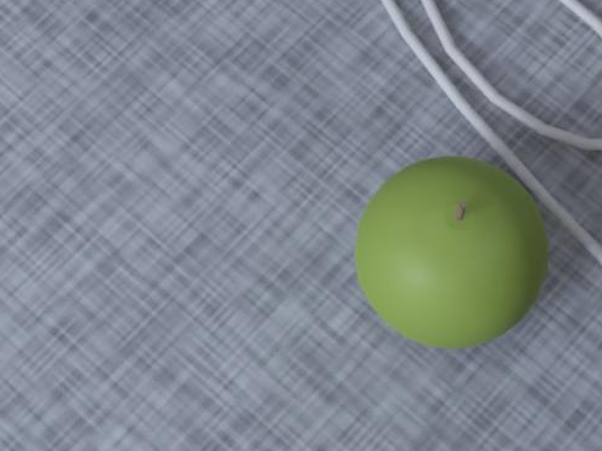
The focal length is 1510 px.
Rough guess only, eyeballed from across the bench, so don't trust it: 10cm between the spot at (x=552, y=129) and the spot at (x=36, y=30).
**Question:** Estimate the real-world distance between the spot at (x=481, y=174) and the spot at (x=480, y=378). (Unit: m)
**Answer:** 0.077 meters

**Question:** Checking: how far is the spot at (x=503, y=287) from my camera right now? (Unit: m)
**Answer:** 0.489 meters

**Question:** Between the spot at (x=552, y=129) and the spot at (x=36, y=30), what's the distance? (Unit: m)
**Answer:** 0.202 meters

